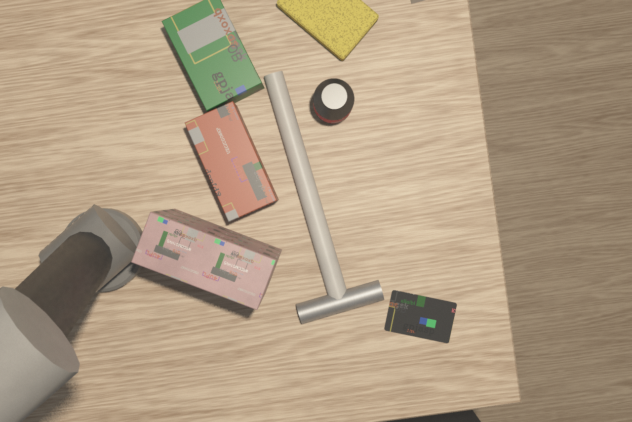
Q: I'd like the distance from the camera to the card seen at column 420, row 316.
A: 138 centimetres
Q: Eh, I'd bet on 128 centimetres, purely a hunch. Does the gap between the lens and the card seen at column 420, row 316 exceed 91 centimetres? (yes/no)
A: yes
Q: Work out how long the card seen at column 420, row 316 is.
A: 9 centimetres
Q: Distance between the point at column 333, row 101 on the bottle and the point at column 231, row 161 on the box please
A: 15 centimetres
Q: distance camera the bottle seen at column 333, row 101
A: 126 centimetres
